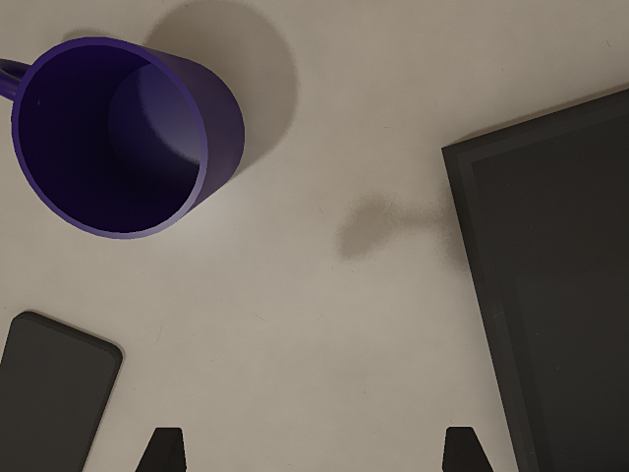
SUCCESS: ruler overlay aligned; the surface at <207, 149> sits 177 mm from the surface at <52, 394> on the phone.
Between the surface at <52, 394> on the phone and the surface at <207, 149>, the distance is 177 mm.
